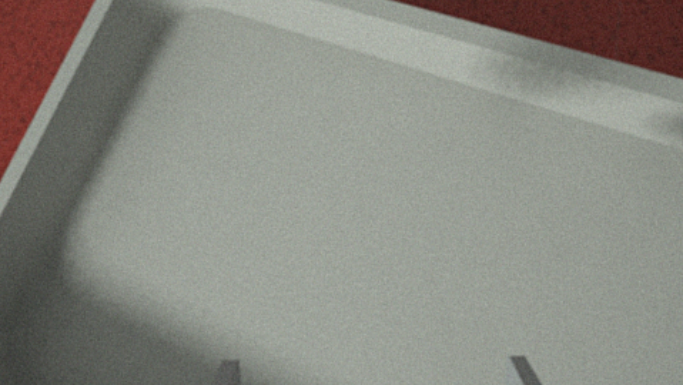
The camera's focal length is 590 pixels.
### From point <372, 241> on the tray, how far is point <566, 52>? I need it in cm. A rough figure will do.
approx. 9 centimeters

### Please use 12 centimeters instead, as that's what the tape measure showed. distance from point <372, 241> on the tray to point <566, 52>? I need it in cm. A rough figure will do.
12 centimeters

